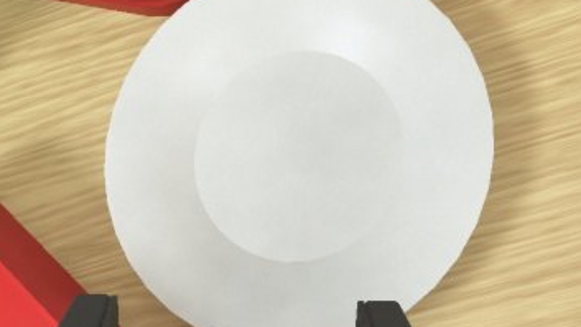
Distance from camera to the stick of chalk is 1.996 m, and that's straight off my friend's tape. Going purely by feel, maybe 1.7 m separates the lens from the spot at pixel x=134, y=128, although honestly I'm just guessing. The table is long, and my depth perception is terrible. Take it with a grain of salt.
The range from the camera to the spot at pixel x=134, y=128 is 0.356 m.
